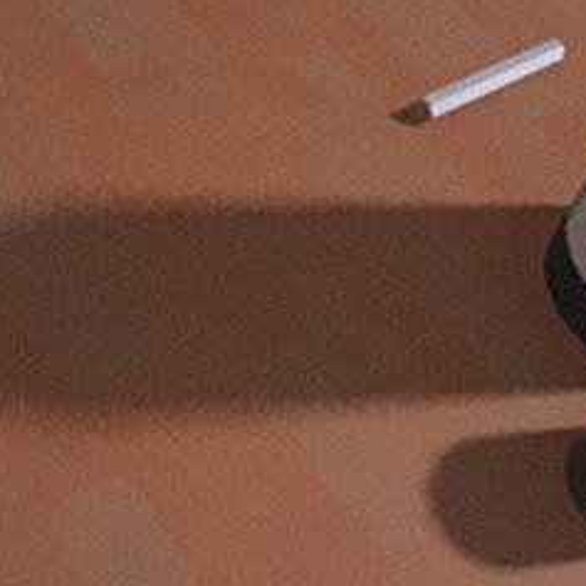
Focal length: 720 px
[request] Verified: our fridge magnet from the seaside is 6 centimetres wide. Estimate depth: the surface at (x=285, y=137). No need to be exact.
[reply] ~23 centimetres
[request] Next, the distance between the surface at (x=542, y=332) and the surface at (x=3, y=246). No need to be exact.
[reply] ~14 centimetres
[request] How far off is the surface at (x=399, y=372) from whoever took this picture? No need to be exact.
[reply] ~18 centimetres
